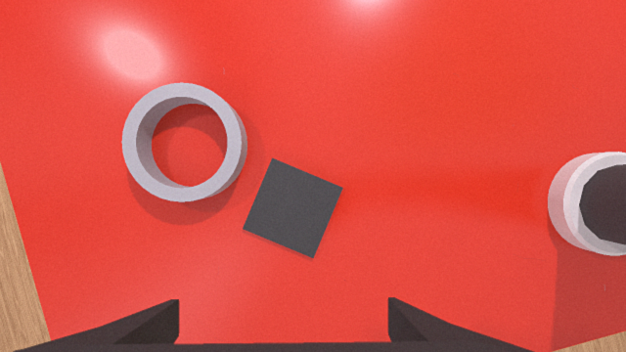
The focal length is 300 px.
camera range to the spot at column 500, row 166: 27.3 cm.
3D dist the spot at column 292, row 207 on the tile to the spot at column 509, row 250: 20.3 cm.
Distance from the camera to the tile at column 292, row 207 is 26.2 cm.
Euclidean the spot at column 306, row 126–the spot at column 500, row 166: 17.8 cm.
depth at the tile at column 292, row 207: 26.2 cm.
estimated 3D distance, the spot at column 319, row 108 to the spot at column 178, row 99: 11.9 cm.
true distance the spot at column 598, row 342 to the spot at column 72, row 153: 157 cm.
